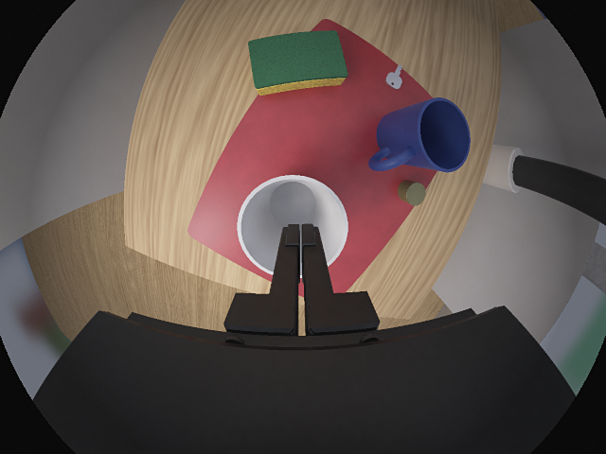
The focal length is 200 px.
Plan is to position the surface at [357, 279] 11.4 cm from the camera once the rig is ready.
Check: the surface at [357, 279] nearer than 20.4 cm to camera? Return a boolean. False
